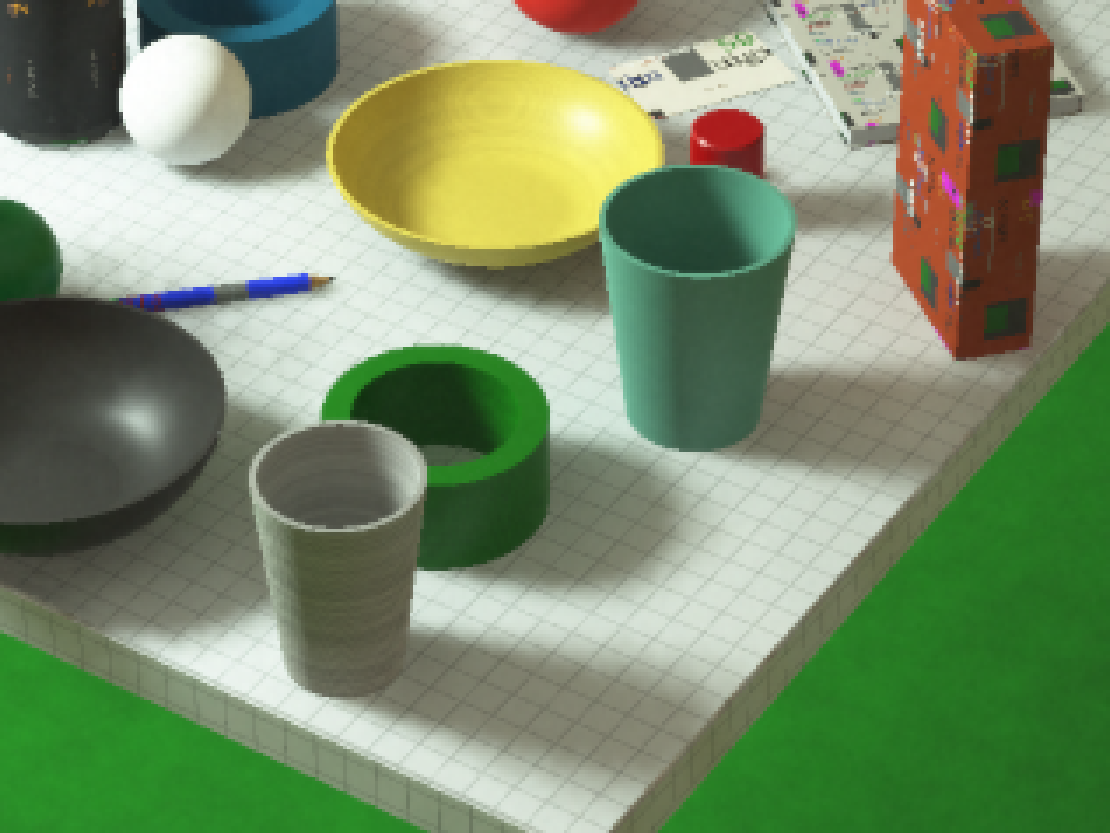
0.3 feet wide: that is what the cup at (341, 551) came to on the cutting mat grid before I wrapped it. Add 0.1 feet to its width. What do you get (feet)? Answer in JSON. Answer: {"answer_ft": 0.4}
